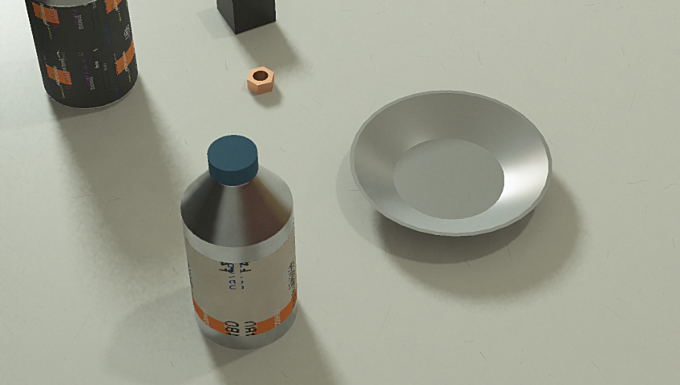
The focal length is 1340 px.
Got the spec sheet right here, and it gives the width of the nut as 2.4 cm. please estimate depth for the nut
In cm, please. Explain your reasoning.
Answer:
True span = 2.4 cm (as stated)
Endpoints: (247, 80), (273, 80)
Span in the image = 273 − 247 = 26 px
Depth = focal length × true span ÷ span in the image = 1340 × 2.4 ÷ 26 = 123.7 cm
